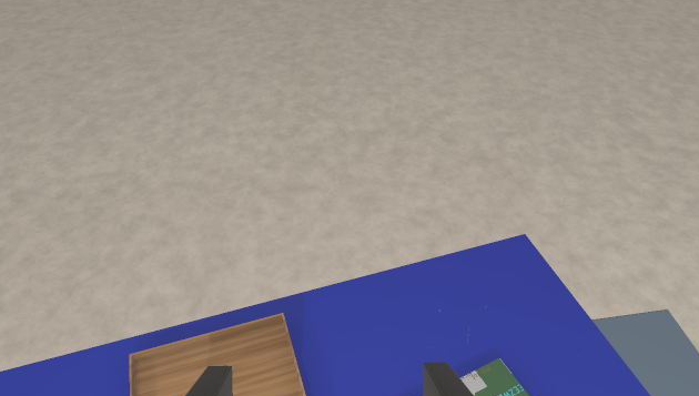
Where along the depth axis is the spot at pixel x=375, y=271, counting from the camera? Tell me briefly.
Somewhere near 1.612 metres.
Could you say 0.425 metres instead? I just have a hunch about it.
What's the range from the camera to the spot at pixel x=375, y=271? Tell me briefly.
Close to 1.612 metres.
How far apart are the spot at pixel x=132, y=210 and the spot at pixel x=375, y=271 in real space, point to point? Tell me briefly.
I get 0.939 metres.
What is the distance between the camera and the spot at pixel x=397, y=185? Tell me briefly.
The camera is 1.91 metres from the spot at pixel x=397, y=185.
